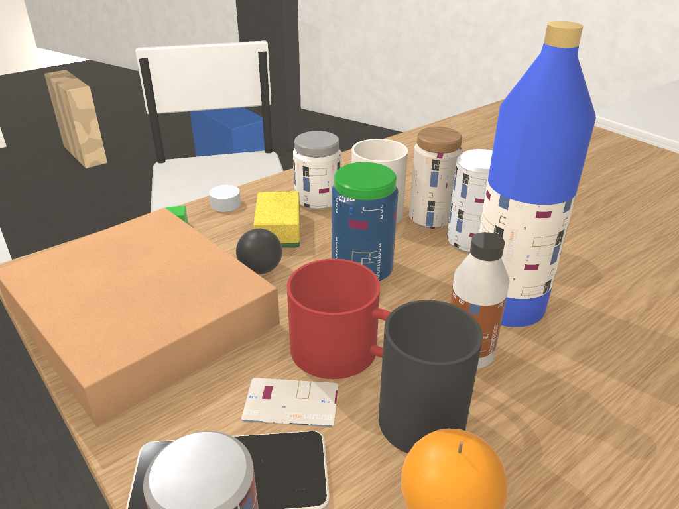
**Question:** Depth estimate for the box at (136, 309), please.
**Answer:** about 0.598 m

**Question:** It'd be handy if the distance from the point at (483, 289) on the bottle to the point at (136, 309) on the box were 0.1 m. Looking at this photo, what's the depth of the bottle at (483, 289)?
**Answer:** about 0.548 m

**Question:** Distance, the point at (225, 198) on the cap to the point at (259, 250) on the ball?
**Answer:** about 0.185 m

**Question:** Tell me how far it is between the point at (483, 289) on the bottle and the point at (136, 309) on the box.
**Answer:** about 0.344 m

